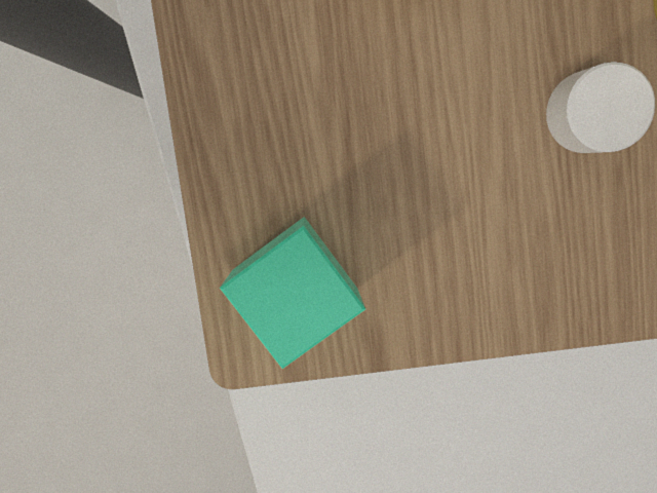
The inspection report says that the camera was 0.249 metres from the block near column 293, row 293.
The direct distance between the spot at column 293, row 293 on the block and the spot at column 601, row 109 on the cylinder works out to 0.16 metres.
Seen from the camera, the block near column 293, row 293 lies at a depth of 0.249 metres.
